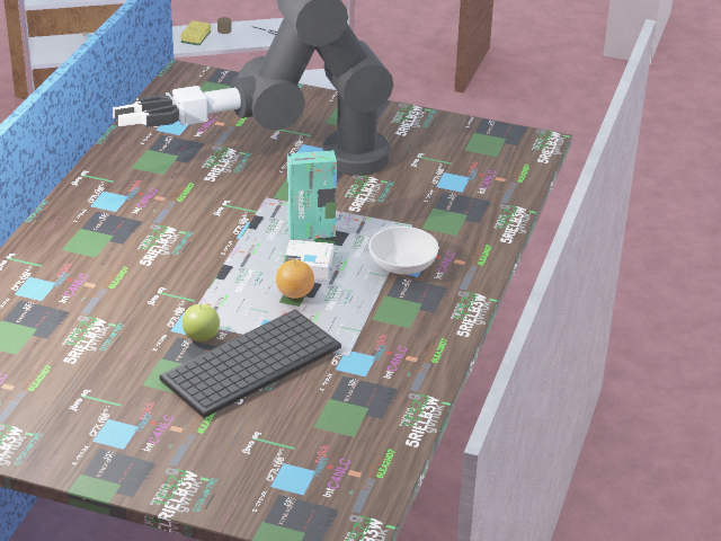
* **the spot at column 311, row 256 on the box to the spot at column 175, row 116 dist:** 39 cm
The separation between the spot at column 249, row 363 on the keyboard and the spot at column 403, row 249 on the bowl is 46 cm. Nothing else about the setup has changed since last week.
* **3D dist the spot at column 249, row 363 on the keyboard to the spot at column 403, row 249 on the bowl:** 46 cm
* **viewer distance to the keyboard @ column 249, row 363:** 279 cm
